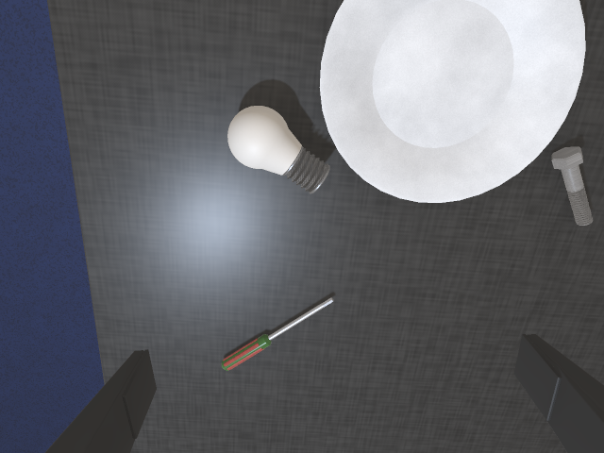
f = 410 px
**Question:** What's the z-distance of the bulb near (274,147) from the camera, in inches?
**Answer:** 10.9 in

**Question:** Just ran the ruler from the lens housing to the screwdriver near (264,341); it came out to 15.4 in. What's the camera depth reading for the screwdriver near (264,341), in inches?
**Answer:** 15.4 in

